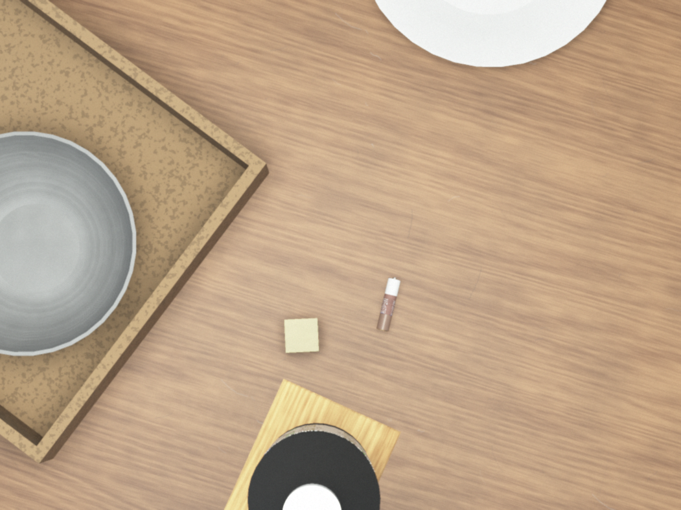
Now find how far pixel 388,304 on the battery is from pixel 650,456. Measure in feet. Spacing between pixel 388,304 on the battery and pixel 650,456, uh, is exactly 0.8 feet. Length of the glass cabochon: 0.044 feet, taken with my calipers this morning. 0.8
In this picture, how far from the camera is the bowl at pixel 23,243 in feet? 4.9
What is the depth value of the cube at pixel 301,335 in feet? 4.8
